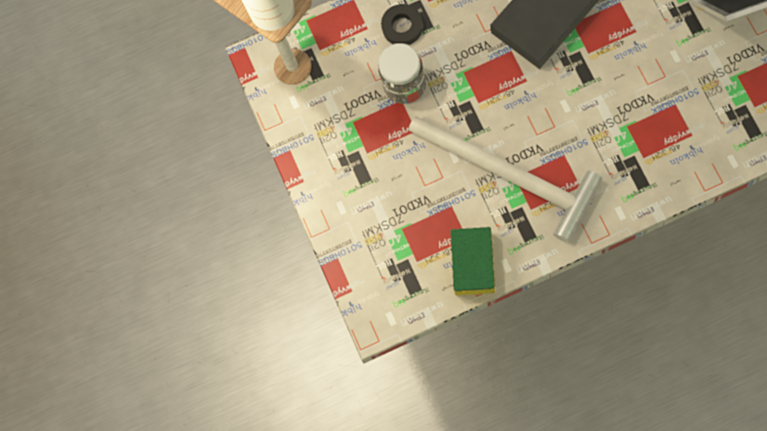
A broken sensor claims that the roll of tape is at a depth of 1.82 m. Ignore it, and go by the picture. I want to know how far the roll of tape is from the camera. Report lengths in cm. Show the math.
Actual span ≈ 6.4 cm
Edges: (381, 24), (422, 24)
Span in pixels = 422 − 381 = 41 px
Focal length ≈ 1490 px
Distance from the camera = focal length × actual span ÷ span in pixels = 1490 × 6.4 ÷ 41 = 232.6 cm
